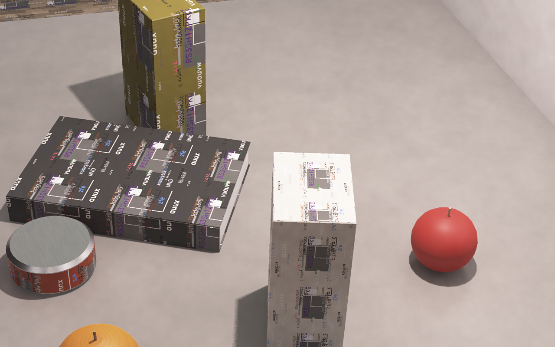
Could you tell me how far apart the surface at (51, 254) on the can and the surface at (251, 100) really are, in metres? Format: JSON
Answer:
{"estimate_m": 0.391}
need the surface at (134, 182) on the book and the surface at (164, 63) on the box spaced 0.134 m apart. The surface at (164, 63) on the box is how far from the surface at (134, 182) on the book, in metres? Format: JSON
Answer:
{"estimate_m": 0.14}
